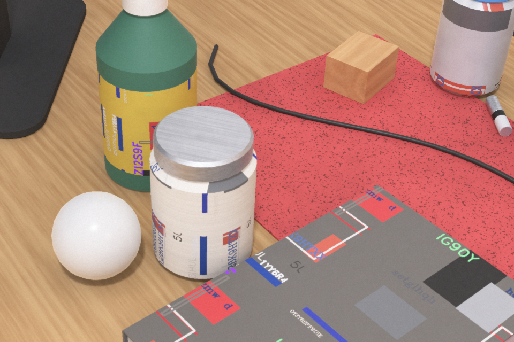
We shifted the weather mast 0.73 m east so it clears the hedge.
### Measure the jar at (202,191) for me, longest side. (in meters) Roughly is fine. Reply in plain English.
The overall length of the jar at (202,191) works out to 0.11 m.

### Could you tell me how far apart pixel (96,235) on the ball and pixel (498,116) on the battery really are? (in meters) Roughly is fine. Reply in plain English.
From pixel (96,235) on the ball to pixel (498,116) on the battery it is 0.35 m.

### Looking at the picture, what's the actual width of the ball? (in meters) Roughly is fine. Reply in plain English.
Edge to edge, the ball spans 0.06 m.

